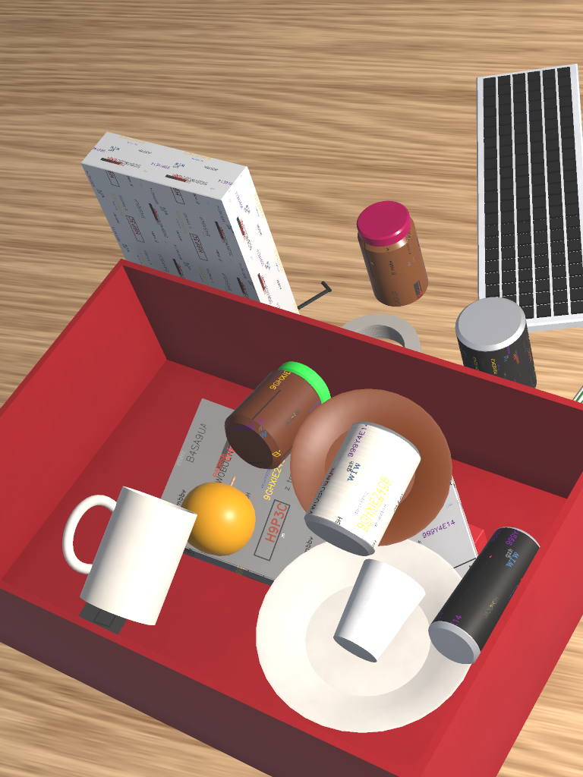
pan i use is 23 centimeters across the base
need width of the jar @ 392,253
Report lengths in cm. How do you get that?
Depth ~ 173.9 cm
Opposite edges: (364, 260), (419, 246)
Apparent size = sqrt((419 - 364)**2 + (260 - 246)**2) = 57 px
Focal length ~ 1530 px
Physical size = depth * apparent size / focal length = 173.9 * 57 / 1530 = 6.5 cm
